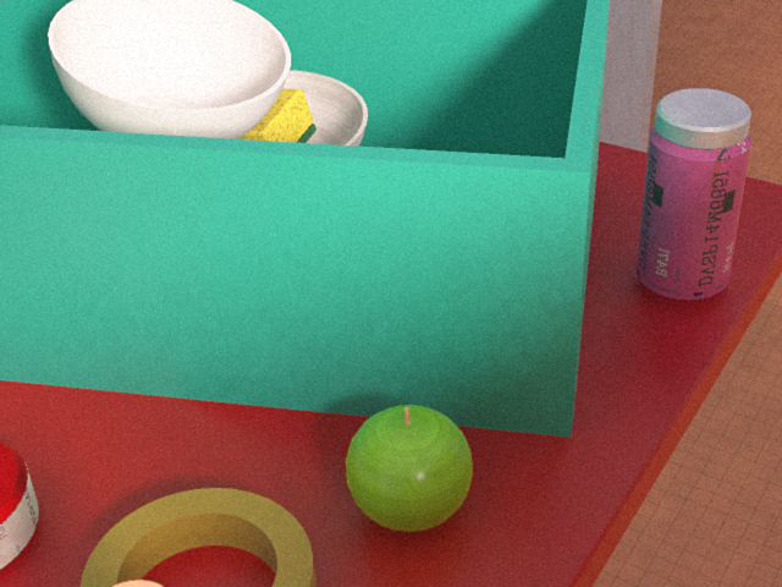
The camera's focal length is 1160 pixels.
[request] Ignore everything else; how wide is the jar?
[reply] Looks like 59 mm.
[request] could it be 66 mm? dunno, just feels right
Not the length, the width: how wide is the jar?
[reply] Around 59 mm across.
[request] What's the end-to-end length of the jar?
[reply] close to 133 mm
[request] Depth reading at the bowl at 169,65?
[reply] It's roughly 767 mm from the lens.
